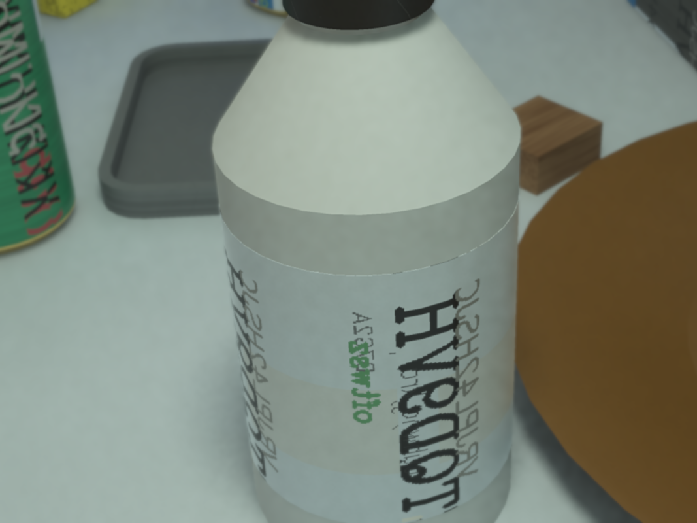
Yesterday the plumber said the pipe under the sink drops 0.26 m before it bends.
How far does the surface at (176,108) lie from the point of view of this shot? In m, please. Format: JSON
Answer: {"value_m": 0.48}
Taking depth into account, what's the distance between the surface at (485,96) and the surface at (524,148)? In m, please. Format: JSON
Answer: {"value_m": 0.17}
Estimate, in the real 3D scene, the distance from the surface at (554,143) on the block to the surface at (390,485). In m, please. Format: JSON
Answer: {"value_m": 0.18}
